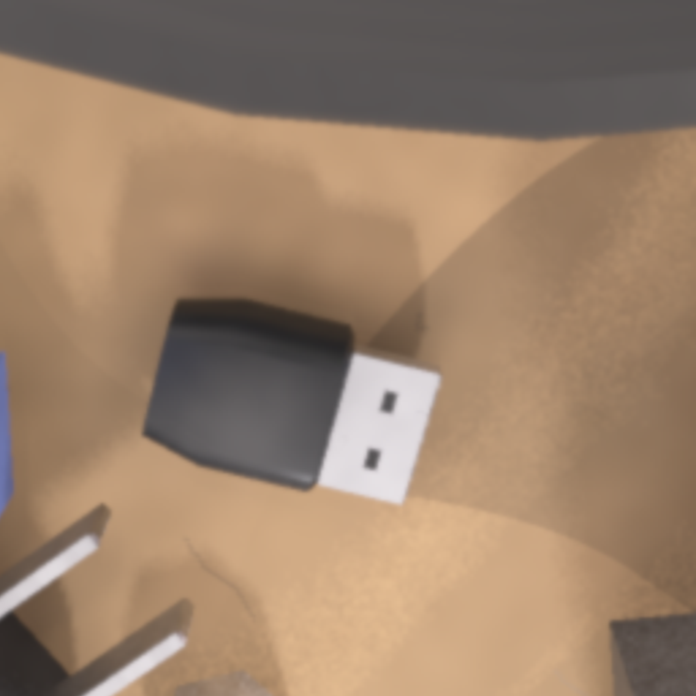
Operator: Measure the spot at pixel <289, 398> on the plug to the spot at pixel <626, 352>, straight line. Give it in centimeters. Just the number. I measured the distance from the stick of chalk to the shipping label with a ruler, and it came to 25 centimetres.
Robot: 3.5
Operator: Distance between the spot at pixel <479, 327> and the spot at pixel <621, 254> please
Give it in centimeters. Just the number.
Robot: 1.6
